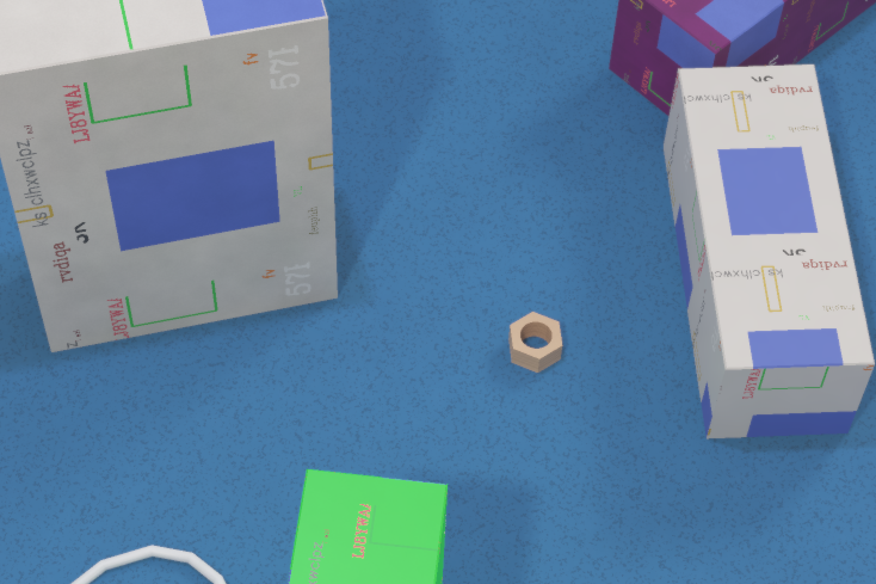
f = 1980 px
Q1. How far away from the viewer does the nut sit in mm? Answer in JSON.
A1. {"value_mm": 1039}

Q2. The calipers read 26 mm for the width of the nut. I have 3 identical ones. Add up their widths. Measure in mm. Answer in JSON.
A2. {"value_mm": 78}

